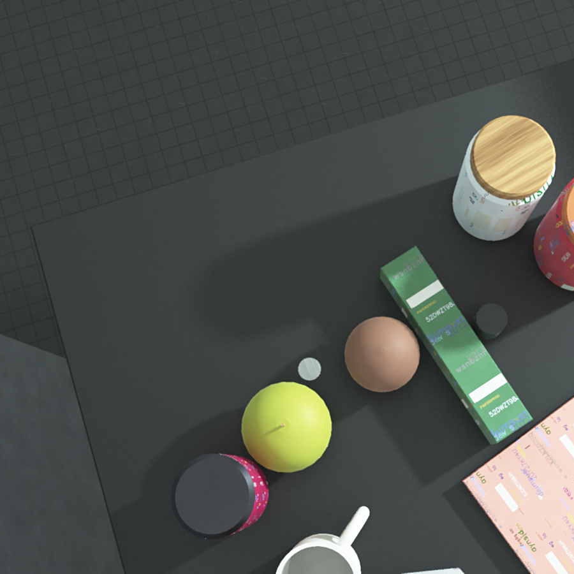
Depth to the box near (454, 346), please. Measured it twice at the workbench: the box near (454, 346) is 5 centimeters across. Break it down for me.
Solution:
Real size ≈ 5.0 cm (from the question)
Edges: (434, 358), (473, 332)
Apparent size = √((473 - 434)² + (358 - 332)²) = 47 px
Focal length ≈ 1030 px
Depth = focal length × real size / apparent size = 1030 × 5.0 / 47 = 109.6 cm
